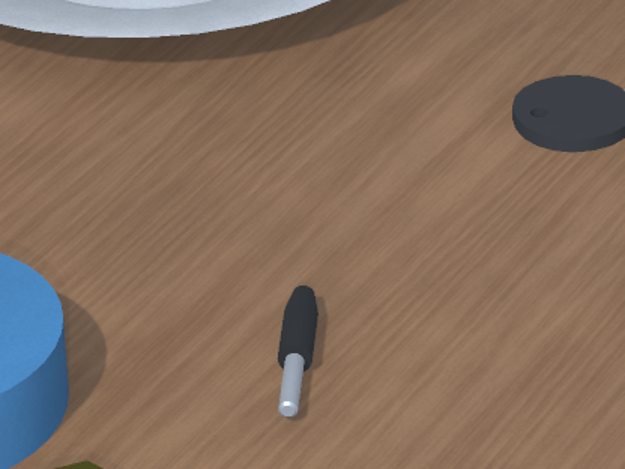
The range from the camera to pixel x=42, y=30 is 831 mm.
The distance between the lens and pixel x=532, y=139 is 814 mm.
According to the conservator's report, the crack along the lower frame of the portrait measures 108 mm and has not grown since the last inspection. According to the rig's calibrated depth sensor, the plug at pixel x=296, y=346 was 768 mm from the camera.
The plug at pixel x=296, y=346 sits 768 mm from the camera.
